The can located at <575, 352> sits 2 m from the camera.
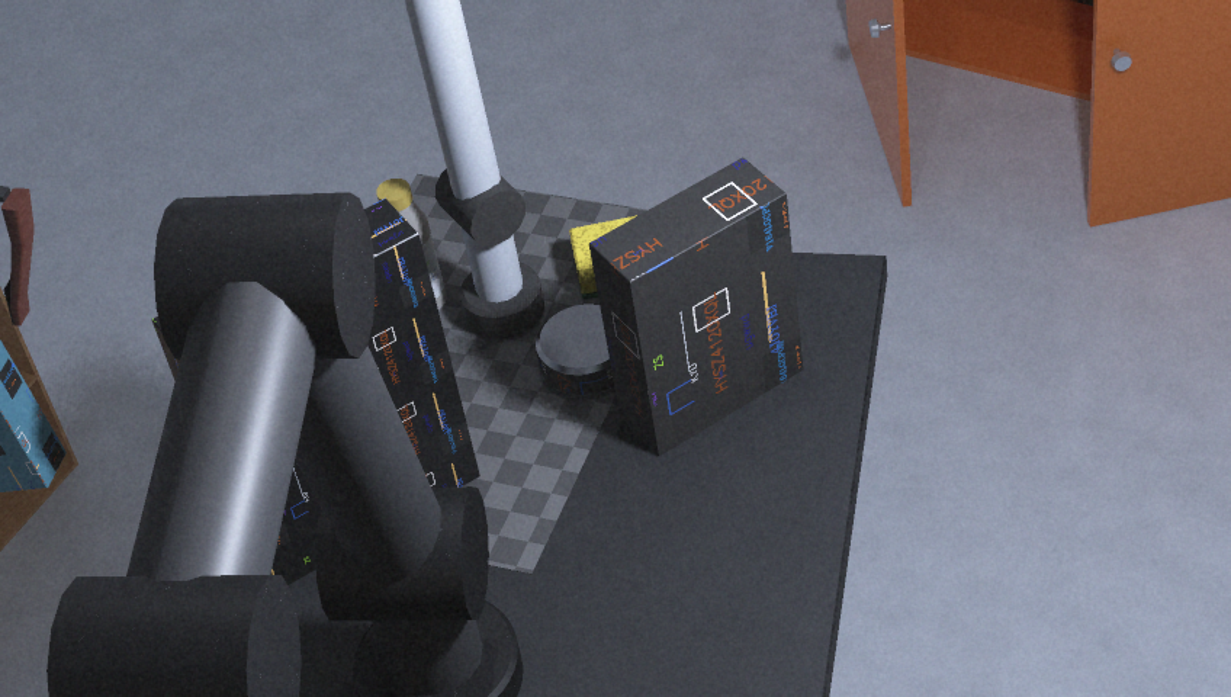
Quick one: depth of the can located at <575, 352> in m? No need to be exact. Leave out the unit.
2

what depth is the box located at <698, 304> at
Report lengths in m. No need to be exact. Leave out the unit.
1.9

